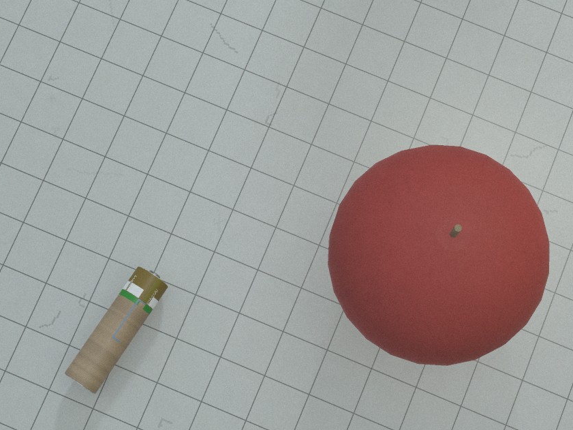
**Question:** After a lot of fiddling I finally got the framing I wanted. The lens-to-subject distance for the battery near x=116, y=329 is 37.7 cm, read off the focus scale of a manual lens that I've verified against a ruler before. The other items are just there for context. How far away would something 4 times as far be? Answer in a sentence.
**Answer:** It works out to 150.8 cm.

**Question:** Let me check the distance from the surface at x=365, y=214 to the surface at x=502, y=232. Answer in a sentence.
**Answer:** The 3D distance between the surface at x=365, y=214 and the surface at x=502, y=232 comes to 3.6 cm.

